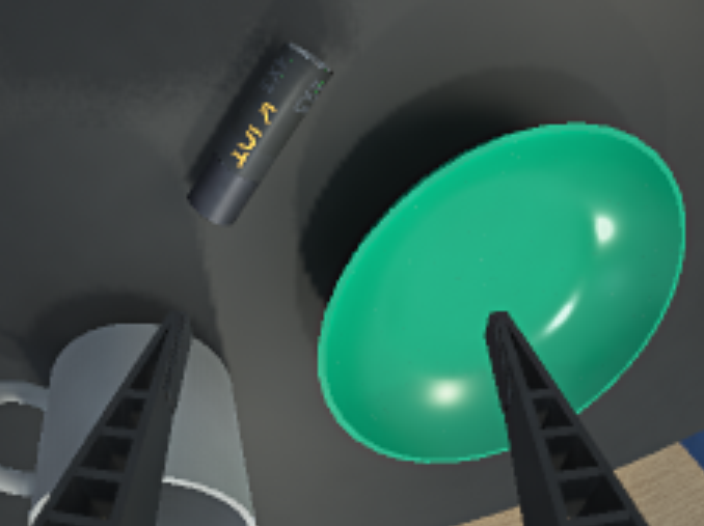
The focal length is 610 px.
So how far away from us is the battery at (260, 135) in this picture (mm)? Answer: I'd estimate 209 millimetres.
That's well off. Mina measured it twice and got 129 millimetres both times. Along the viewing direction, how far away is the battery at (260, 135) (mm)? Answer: The camera is 129 millimetres from the battery at (260, 135).
